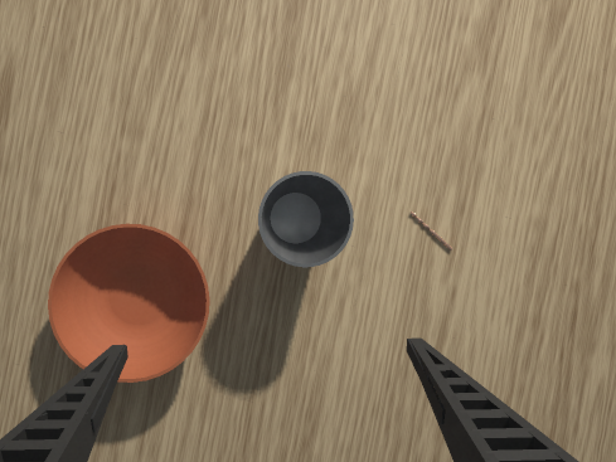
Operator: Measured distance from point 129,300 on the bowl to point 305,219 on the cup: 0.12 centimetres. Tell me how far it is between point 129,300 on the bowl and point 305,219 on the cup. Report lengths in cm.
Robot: 0.12 centimetres can't be right. It looks like about 18.8 centimetres.
